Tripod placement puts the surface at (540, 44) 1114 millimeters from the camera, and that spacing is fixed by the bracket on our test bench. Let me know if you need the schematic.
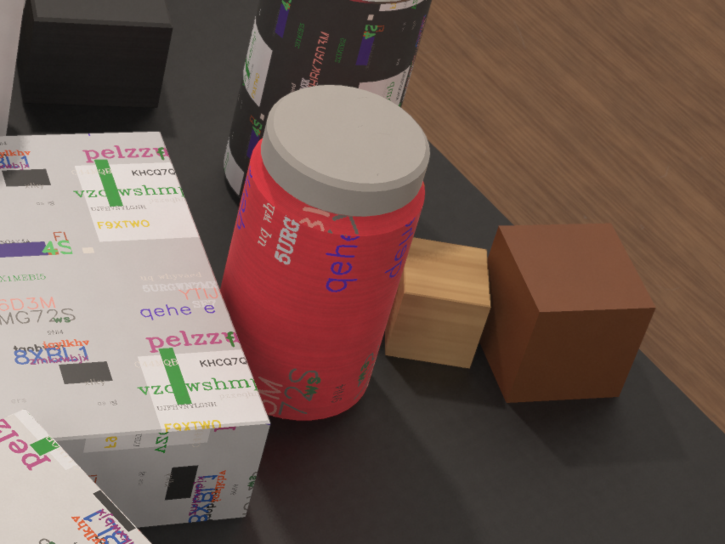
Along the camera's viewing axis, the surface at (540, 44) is 1114 millimeters out.
